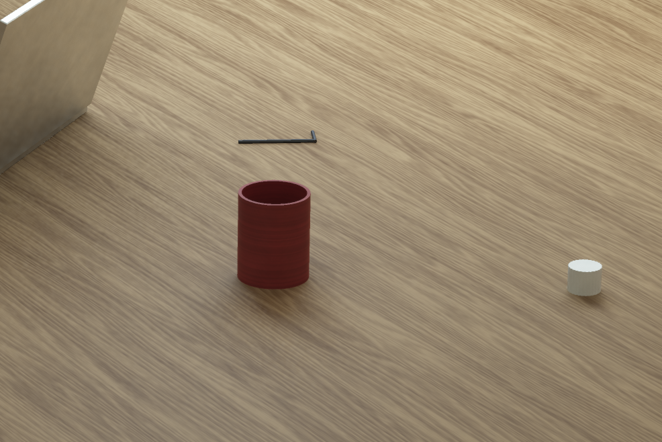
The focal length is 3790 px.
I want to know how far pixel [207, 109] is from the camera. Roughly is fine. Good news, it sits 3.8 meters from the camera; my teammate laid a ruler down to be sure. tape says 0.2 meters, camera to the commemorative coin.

The answer is 3.8 meters.

